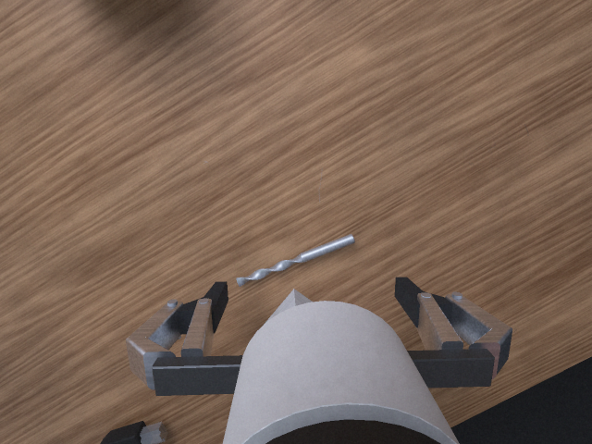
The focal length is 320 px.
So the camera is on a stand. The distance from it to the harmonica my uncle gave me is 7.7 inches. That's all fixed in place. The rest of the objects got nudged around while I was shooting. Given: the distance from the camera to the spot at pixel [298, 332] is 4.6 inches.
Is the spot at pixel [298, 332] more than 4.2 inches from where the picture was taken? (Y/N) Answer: Y
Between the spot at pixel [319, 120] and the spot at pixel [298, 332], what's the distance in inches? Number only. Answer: 7
